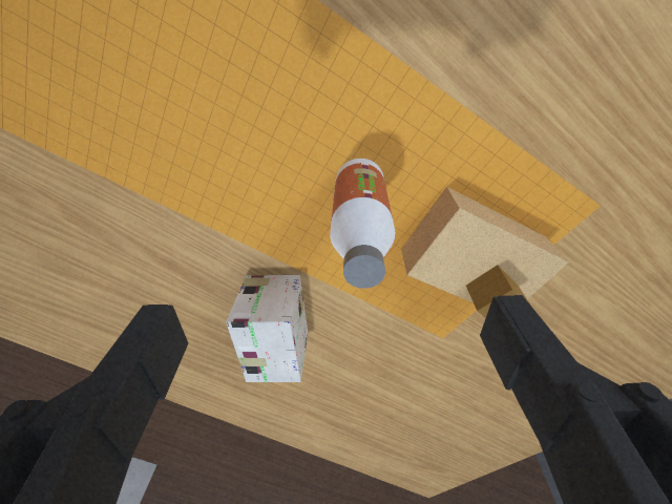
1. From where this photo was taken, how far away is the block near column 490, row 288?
13.7 inches.
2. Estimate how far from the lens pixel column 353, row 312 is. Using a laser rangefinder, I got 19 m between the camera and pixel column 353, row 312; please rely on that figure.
That 19 m doesn't fit this picture. I'd estimate 19.1 inches.
